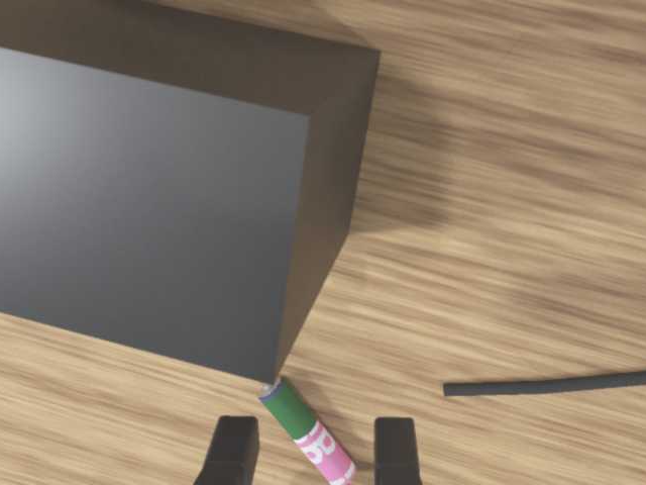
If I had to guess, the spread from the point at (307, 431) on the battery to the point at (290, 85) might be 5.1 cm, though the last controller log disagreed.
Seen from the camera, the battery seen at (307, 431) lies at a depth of 20.8 cm.
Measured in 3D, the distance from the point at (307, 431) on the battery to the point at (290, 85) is 13.3 cm.
